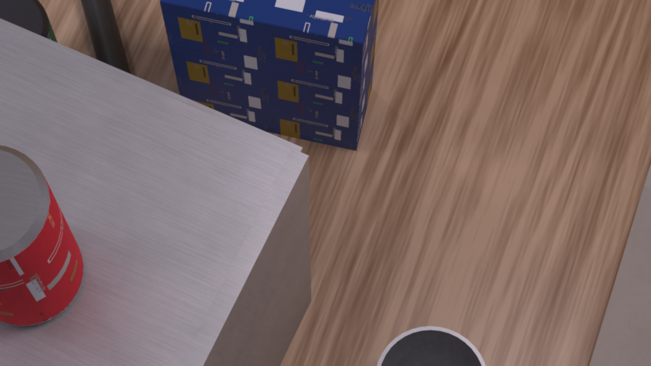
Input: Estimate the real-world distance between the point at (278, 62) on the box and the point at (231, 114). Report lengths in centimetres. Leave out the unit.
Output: 13
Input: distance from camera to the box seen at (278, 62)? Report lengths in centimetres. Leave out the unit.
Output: 108
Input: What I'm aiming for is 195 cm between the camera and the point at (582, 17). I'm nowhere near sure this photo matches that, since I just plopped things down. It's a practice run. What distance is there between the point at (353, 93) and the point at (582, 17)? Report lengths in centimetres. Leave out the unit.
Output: 27
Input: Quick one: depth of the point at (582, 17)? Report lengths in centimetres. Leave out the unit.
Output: 125
